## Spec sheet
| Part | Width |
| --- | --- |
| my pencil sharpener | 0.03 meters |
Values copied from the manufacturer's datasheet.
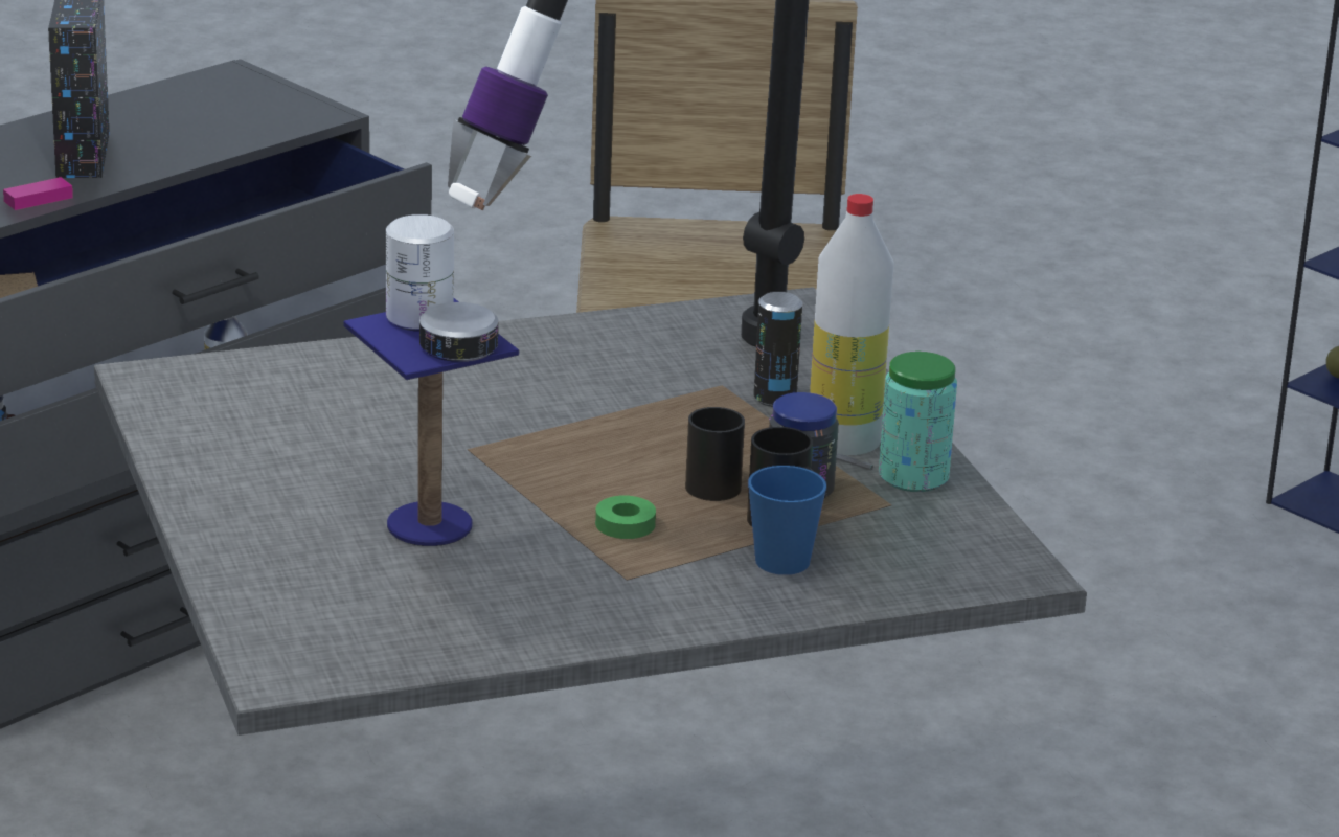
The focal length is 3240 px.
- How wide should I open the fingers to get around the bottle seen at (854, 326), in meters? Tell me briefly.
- roughly 0.09 meters
